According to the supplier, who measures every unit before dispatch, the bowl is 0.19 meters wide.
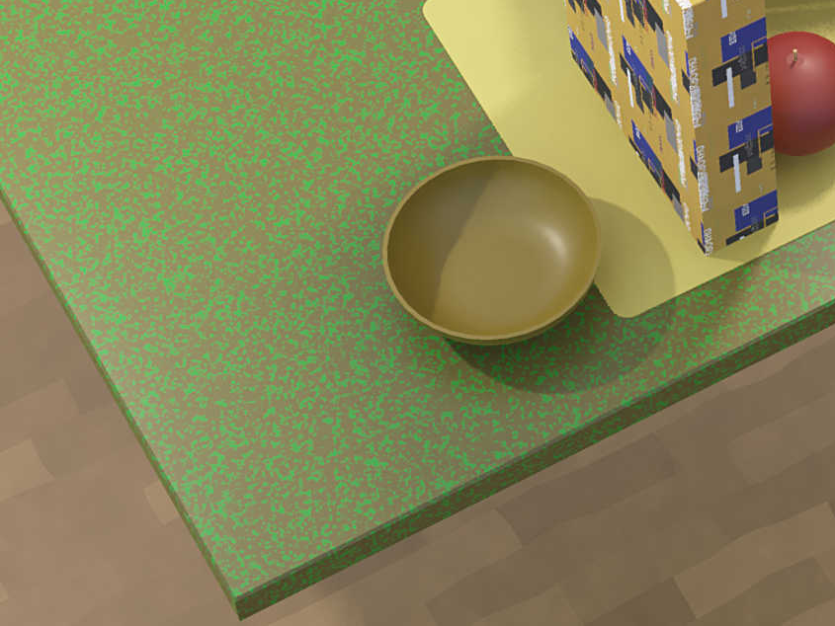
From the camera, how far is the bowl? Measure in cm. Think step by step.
Physical span ~ 19.0 cm (given)
Opposite edges: (386, 277), (599, 223)
Span in pixels = sqrt((599 - 386)**2 + (277 - 223)**2) = 220 px
Focal length ~ 4350 px
Distance from the camera = focal length * physical span / span in pixels = 4350 * 19.0 / 220 = 375.7 cm
